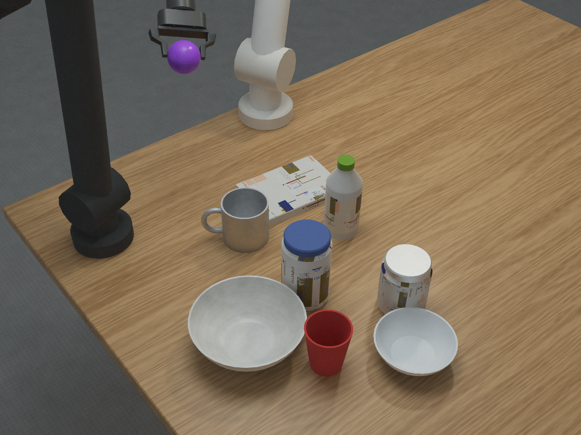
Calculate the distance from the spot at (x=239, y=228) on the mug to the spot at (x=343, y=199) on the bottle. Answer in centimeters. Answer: ~18.7 centimetres.
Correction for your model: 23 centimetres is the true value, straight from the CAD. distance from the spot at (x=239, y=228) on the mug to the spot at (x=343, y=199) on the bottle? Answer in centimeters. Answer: 23 centimetres.
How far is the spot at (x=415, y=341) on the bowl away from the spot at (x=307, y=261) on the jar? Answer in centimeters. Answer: ~27 centimetres.
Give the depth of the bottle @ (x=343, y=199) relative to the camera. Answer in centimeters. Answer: ~161 centimetres.
